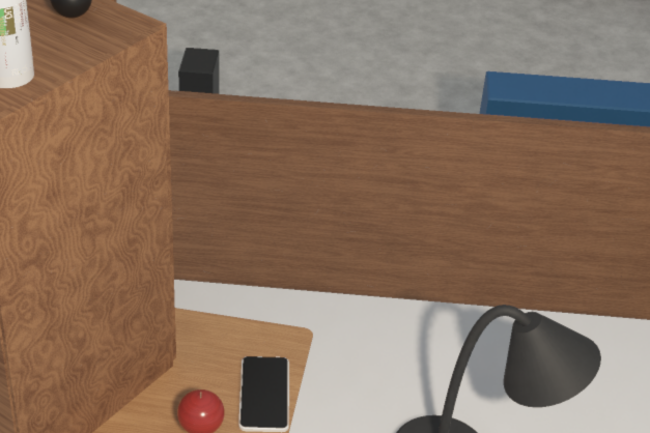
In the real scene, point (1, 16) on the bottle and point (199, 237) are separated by 3.4 ft, point to point.
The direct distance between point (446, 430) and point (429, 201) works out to 2 ft.
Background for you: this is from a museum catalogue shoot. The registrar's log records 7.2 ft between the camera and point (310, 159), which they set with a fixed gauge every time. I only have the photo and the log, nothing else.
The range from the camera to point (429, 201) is 7.3 ft.
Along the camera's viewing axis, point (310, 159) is 7.2 ft out.
